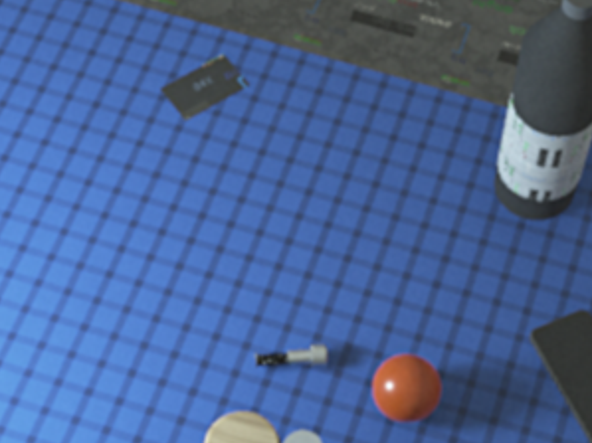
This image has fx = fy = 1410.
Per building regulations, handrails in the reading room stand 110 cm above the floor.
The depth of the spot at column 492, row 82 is 256 cm.
